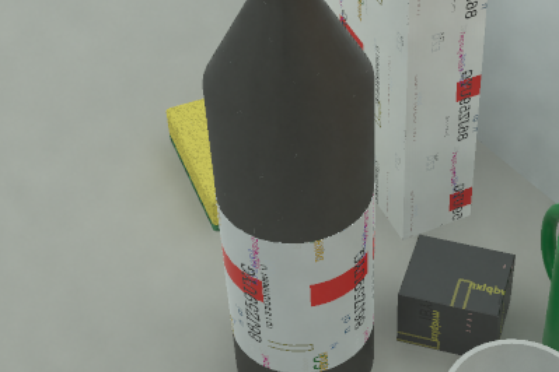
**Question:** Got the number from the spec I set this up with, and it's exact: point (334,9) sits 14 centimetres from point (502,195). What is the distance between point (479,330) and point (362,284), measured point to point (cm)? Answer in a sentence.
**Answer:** The segment joining point (479,330) and point (362,284) has a length of 7.7 centimeters.

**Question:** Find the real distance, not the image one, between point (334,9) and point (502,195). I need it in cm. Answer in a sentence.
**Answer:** Taking depth into account, point (334,9) and point (502,195) are 14 centimeters apart.

